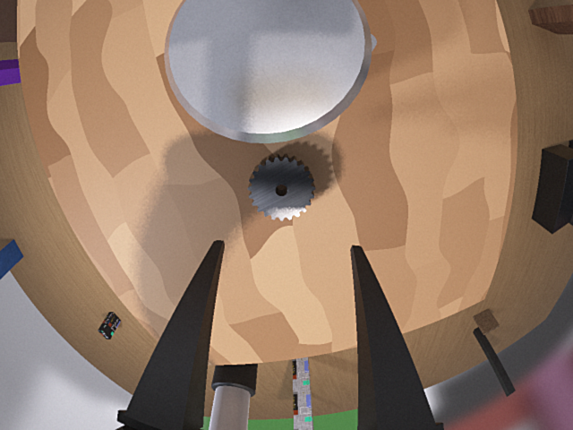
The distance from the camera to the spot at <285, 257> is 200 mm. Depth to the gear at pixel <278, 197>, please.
161 mm
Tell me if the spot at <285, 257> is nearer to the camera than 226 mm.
yes
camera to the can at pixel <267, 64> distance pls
55 mm
